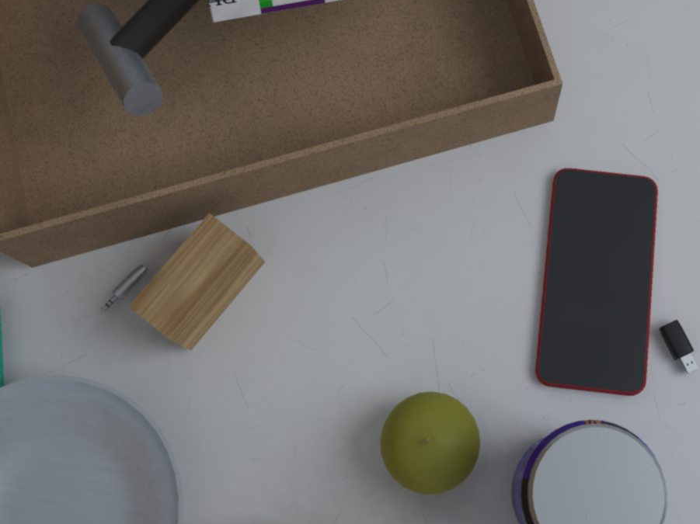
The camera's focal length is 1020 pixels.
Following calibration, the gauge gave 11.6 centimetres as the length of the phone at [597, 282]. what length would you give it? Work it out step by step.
True span = 11.6 cm (given)
Answer: 11.6 cm
